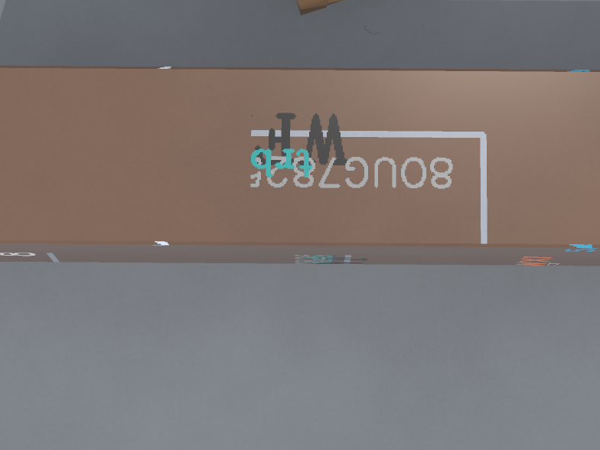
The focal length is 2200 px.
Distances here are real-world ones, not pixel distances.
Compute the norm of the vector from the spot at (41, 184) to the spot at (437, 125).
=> 10.4 centimetres
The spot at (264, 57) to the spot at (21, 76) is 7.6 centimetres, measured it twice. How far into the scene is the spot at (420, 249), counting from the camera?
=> 57.3 centimetres
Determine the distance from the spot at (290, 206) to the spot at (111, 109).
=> 5.3 centimetres
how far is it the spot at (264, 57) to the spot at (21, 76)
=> 7.6 centimetres
